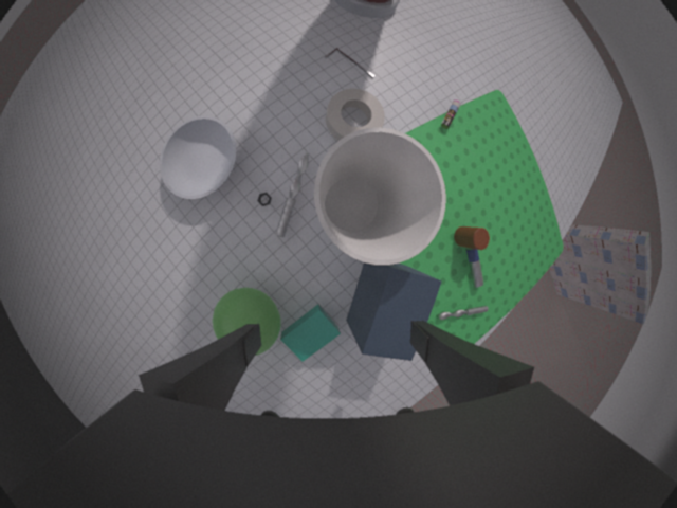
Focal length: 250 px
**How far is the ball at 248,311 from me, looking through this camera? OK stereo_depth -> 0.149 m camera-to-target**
0.149 m from the camera.

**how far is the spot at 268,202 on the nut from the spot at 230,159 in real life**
0.044 m

